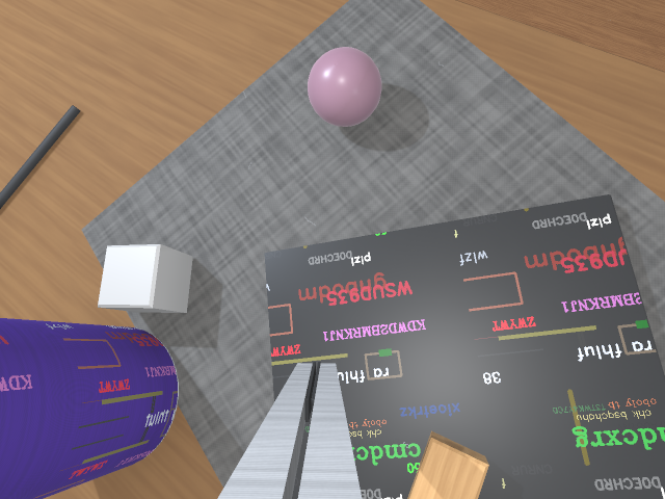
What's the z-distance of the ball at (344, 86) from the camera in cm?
20.5
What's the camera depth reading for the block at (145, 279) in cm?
21.1
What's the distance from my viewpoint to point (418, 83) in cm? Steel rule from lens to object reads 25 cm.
25
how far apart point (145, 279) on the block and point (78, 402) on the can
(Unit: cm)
7.1
